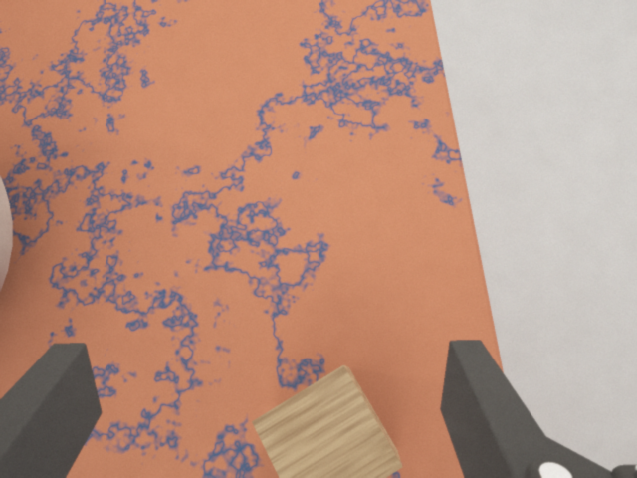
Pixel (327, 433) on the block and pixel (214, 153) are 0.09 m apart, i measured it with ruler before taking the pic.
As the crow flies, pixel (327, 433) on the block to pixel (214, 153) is 0.09 m.
